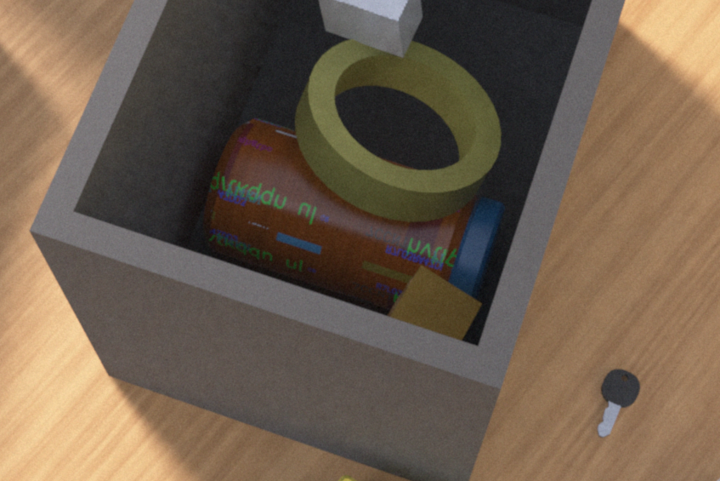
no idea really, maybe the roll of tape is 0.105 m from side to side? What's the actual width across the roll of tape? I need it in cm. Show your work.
Distance from the camera ≈ 76.8 cm
Edges: (305, 89), (489, 168)
Size in the image = √((489 − 305)² + (168 − 89)²) = 200 px
Focal length ≈ 1540 px
True size = distance from the camera × size in the image ÷ focal length = 76.8 × 200 ÷ 1540 = 10.0 cm
